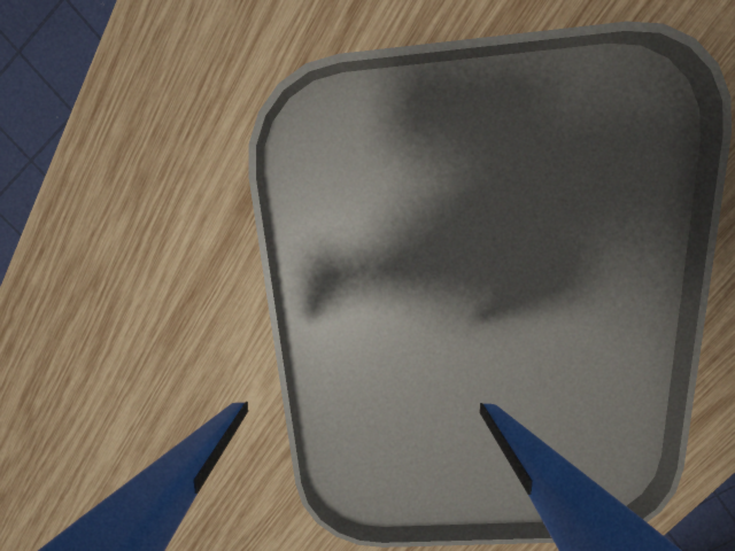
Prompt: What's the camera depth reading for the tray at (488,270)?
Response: 0.162 m

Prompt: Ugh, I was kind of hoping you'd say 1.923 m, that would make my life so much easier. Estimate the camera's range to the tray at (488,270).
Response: 0.162 m

